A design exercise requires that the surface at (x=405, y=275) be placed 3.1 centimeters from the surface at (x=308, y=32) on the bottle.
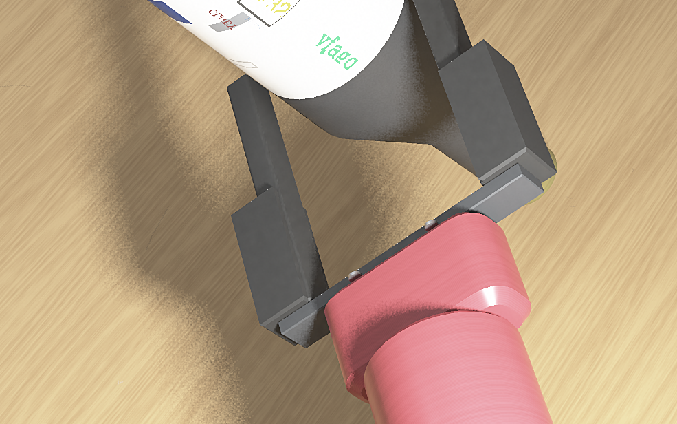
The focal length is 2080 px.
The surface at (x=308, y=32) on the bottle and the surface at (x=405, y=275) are 10.9 centimeters apart.
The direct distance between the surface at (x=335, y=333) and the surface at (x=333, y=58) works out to 11.5 centimeters.
